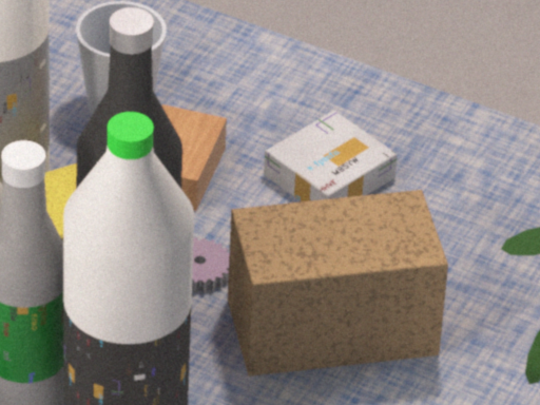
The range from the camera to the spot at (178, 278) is 2.2 m.
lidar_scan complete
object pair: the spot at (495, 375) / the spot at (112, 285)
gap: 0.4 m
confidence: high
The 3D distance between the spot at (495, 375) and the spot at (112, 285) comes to 0.4 m.
